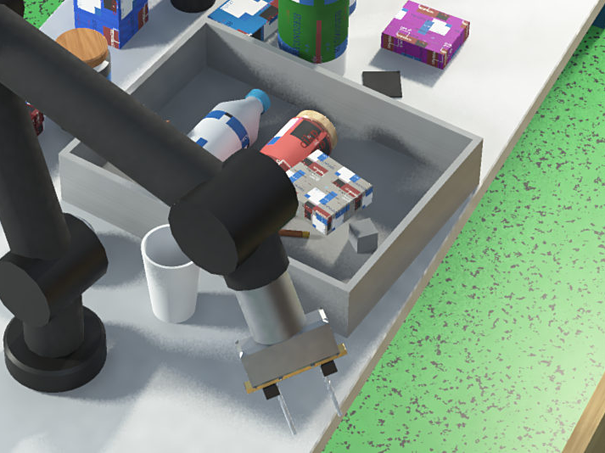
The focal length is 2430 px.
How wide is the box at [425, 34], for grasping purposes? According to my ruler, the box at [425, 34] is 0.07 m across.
0.07 m

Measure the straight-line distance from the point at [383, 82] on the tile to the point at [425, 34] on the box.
around 0.07 m

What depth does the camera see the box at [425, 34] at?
around 2.28 m

